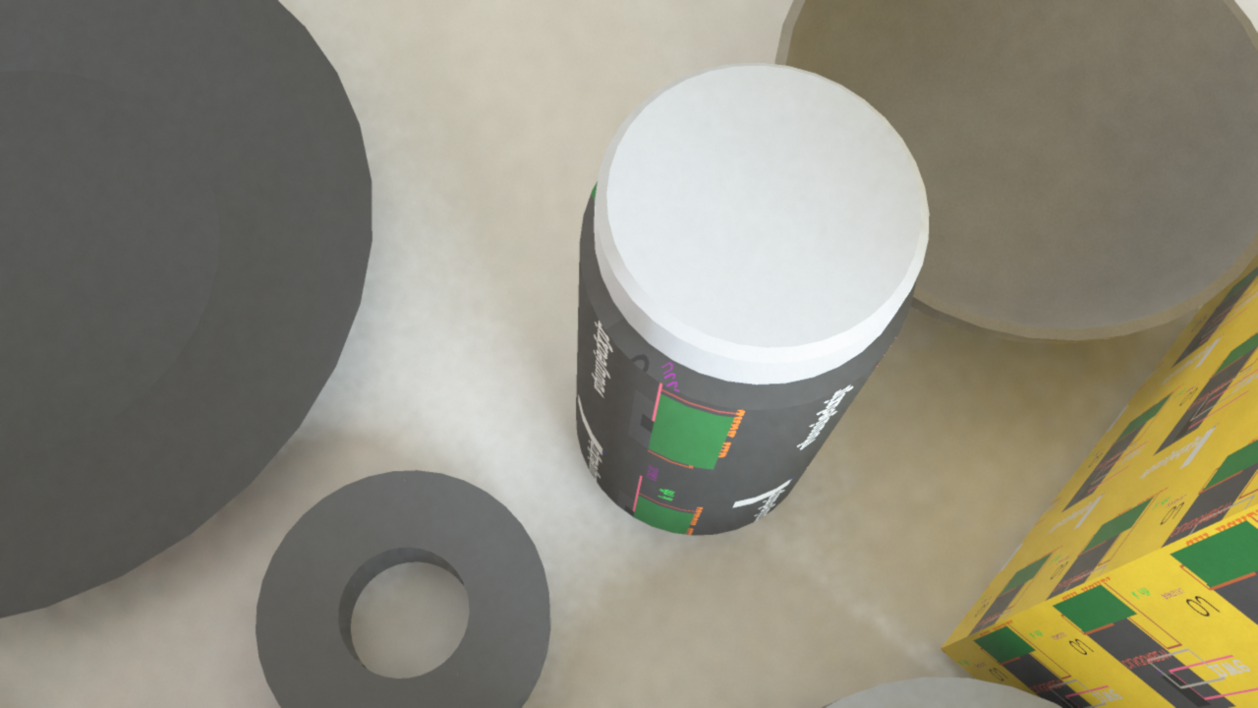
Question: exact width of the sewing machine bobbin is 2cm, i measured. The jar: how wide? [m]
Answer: About 0.061 meters.

